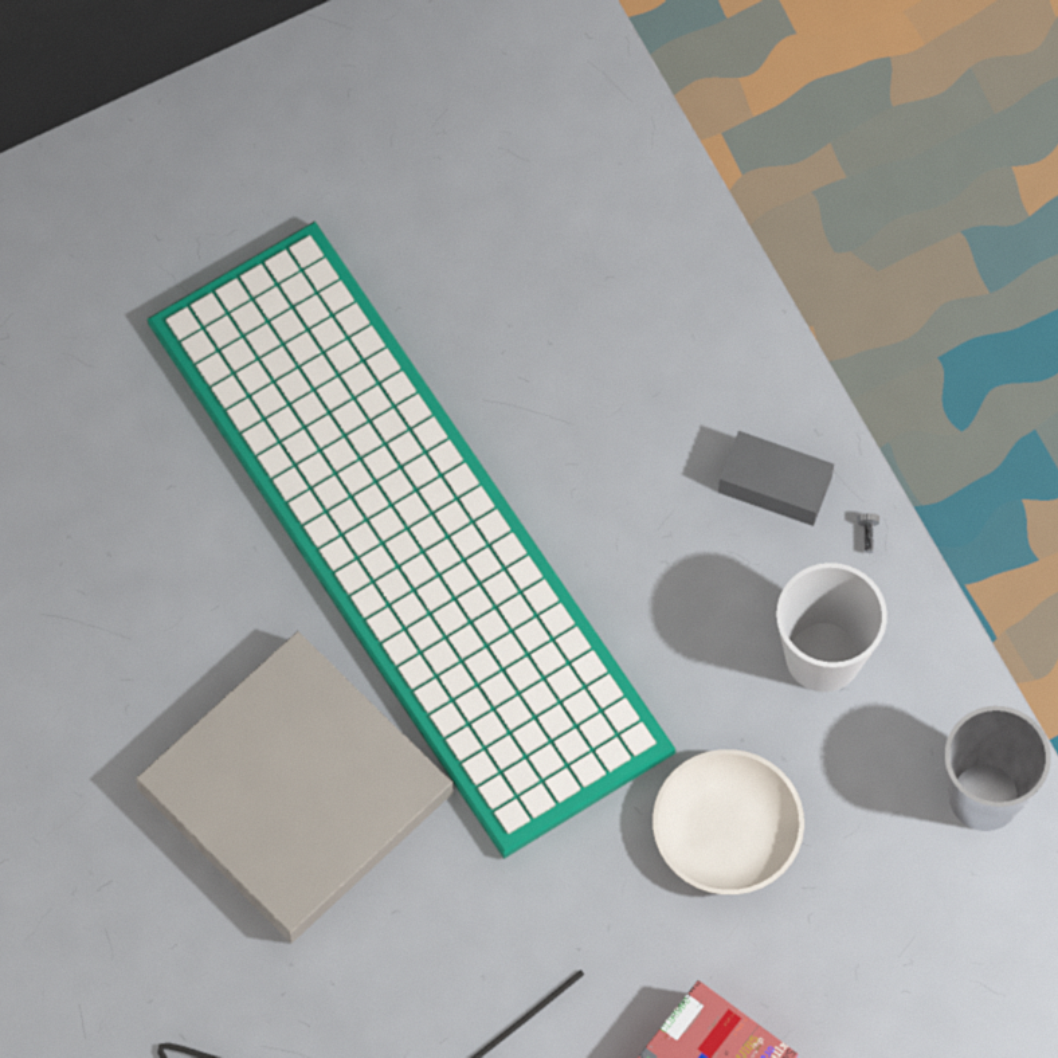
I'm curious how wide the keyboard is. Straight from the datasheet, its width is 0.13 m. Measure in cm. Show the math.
Physical size ≈ 13.0 cm (given)
No estimate is needed, so the answer is 13.0 cm.
